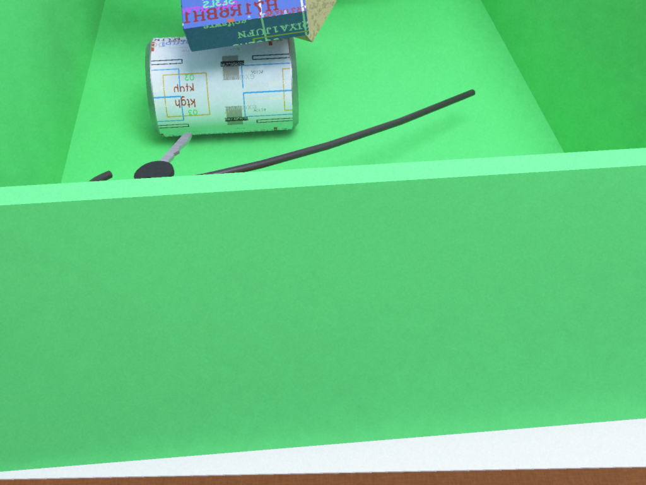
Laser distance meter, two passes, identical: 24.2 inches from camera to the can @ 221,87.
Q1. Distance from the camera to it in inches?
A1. 24.2

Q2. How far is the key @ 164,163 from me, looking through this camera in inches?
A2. 20.5

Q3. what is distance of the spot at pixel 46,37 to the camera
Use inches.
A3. 23.8

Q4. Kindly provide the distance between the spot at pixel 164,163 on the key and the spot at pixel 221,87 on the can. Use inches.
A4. 4.6

